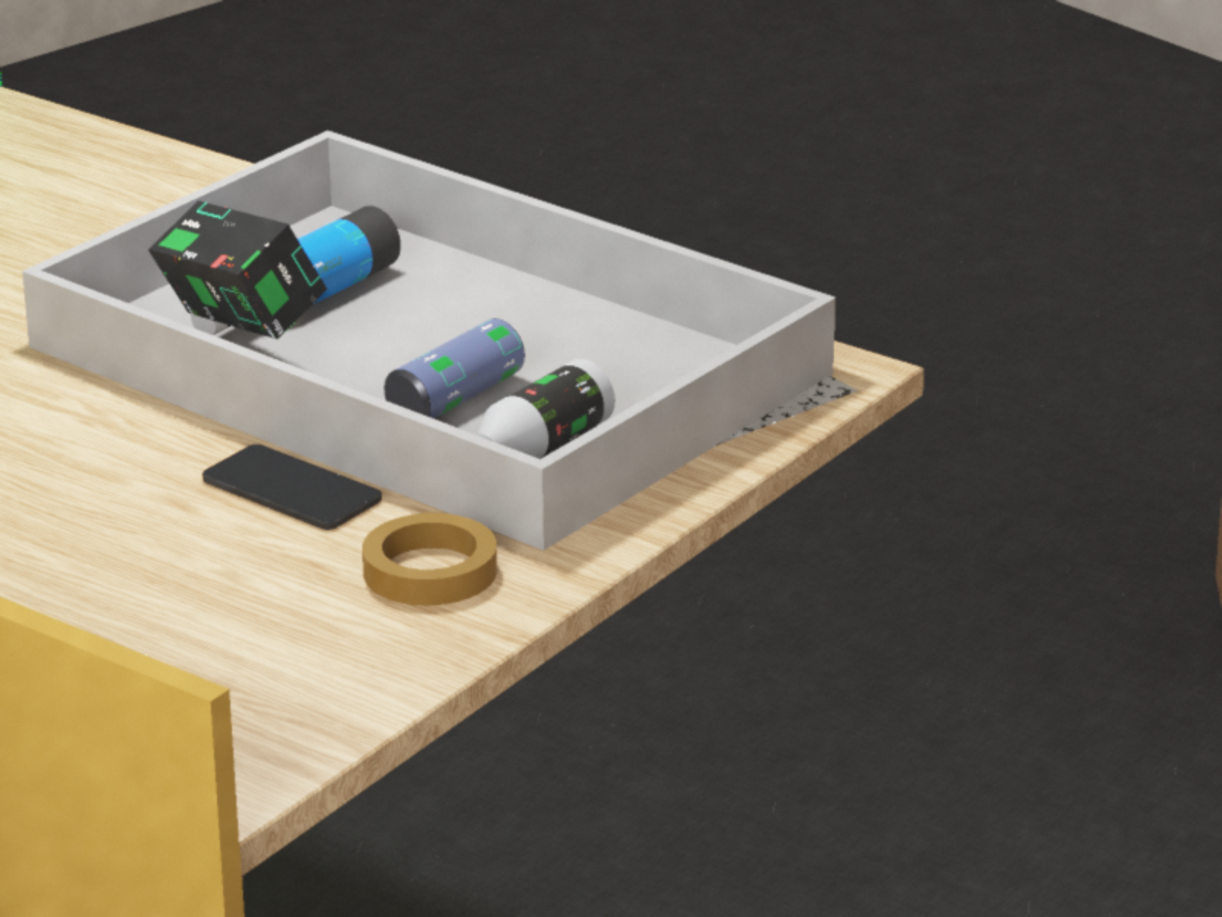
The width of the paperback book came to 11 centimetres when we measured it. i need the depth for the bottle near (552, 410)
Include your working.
True size ≈ 5.6 cm
Edges: (530, 385), (563, 443)
Size in pixels = √((563 − 530)² + (443 − 385)²) = 67 px
Focal length ≈ 3720 px
Depth = focal length × true size ÷ size in pixels = 3720 × 5.6 ÷ 67 = 310.9 cm
